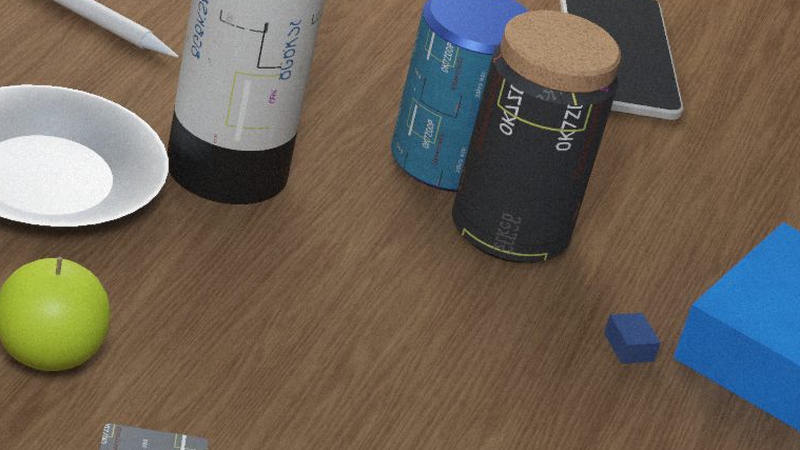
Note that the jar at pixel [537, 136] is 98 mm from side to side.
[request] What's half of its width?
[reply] Going by the figure you gave, it's 49 mm.
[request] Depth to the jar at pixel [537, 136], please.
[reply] It's 1579 mm away.
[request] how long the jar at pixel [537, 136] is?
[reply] It's 202 mm long.
